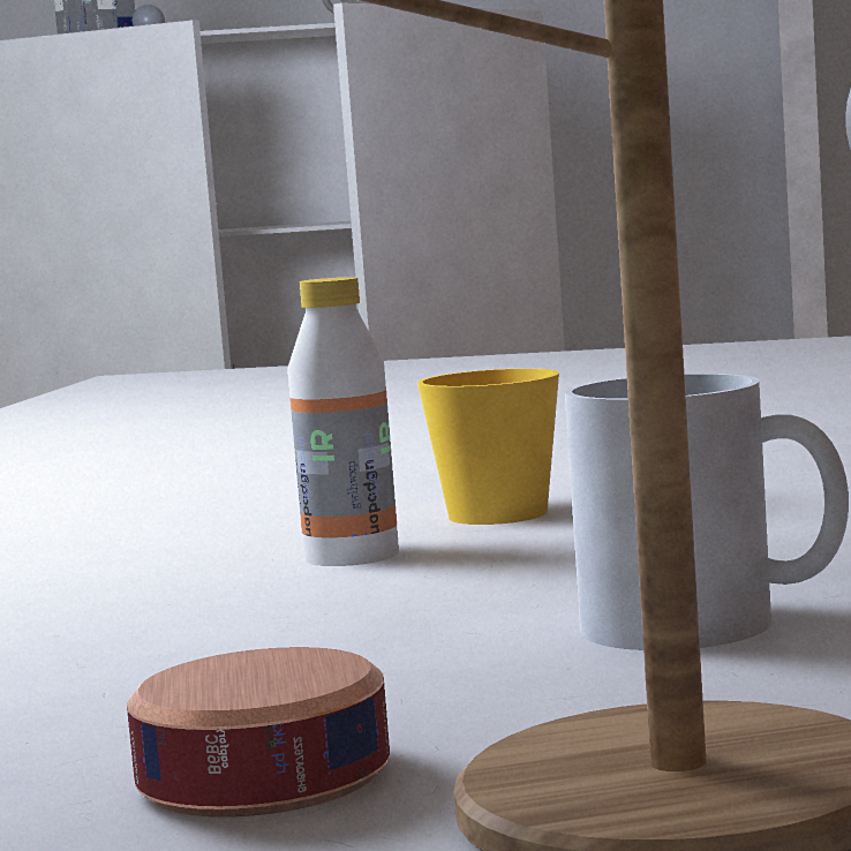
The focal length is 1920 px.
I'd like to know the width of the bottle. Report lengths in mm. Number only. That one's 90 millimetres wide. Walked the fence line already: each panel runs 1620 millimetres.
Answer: 90
